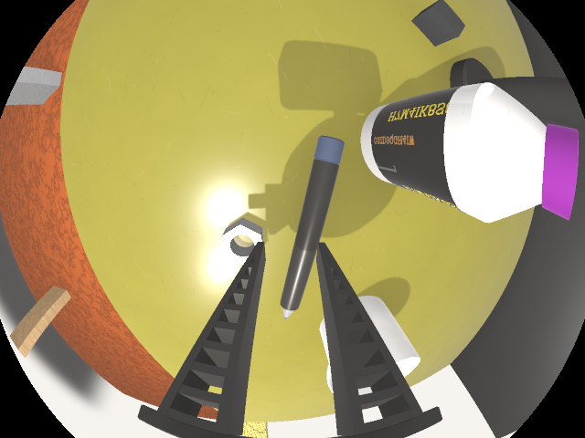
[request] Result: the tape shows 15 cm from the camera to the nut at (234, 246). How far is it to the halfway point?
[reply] That comes to 7.5 cm.
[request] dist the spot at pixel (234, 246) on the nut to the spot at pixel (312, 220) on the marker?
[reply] The distance from the spot at pixel (234, 246) on the nut to the spot at pixel (312, 220) on the marker is 6.6 cm.
